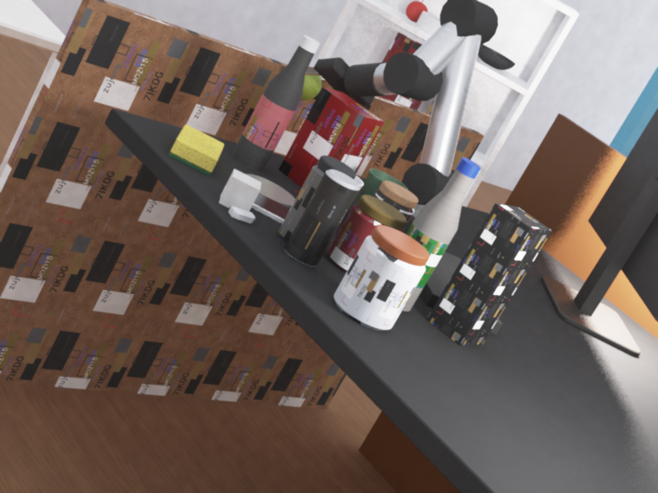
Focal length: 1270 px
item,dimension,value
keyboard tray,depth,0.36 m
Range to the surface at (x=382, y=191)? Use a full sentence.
The z-distance from the camera to the surface at (x=382, y=191) is 2.01 m.
